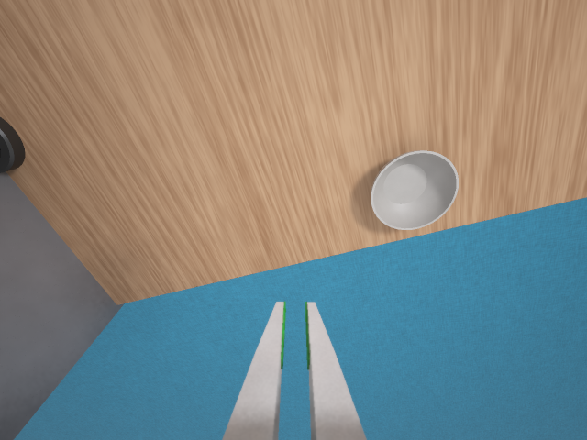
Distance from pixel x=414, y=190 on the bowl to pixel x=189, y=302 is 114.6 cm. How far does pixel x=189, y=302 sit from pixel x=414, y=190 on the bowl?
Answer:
114.6 cm
